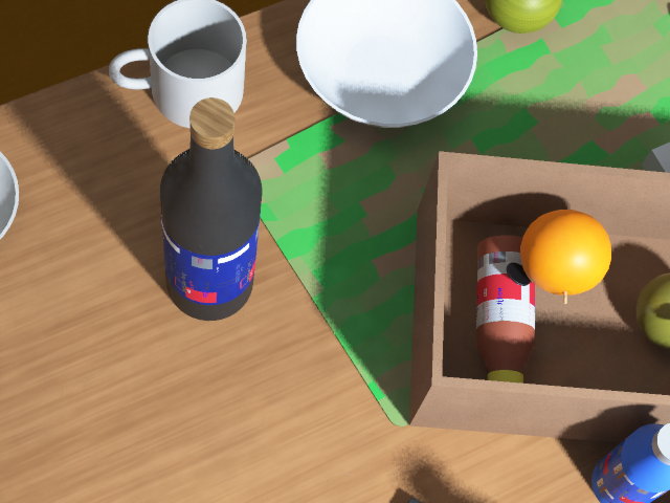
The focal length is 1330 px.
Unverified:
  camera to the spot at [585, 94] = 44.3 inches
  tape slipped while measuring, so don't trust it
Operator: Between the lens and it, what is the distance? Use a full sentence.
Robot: The z-distance from the camera to the spot at [585, 94] is 49.8 inches.
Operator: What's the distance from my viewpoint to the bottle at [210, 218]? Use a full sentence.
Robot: The distance from the camera to the bottle at [210, 218] is 37.9 inches.
